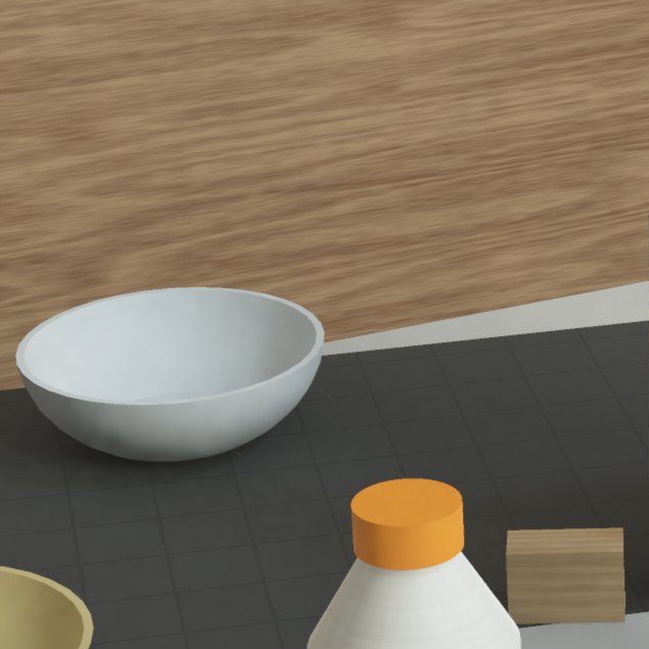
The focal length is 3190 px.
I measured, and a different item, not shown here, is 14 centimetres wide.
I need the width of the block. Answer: 4 centimetres
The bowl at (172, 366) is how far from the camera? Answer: 128.4 centimetres
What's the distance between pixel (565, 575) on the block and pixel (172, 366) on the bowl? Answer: 26.3 centimetres
